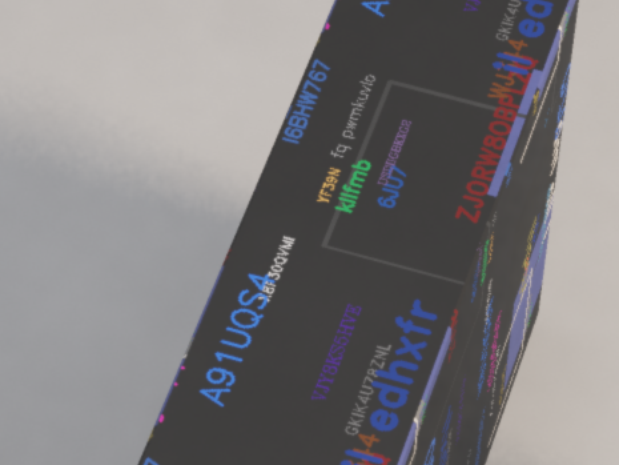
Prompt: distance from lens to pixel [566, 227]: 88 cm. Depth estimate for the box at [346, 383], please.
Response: That's 69.1 cm.

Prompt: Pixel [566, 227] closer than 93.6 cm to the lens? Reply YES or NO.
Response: YES.

